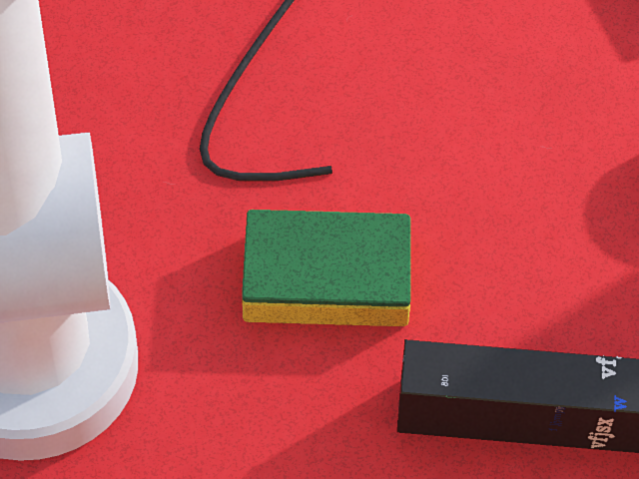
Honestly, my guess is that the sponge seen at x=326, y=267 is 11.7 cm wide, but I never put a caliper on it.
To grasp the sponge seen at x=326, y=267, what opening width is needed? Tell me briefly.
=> I'd say 7.4 cm.
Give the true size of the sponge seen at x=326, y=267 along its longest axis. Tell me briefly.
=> About 10.5 cm.
